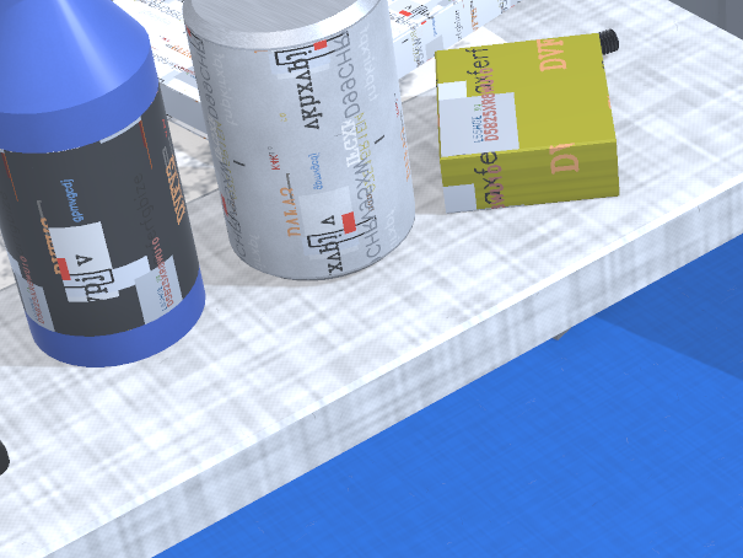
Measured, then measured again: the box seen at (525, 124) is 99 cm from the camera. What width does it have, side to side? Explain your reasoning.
Depth ≈ 99.0 cm (as stated)
Opposite edges: (439, 131), (610, 114)
Apparent size = √((610 - 439)² + (131 - 114)²) = 172 px
Focal length ≈ 2040 px
Real size = depth · apparent size / focal length = 99.0 · 172 / 2040 = 8.3 cm
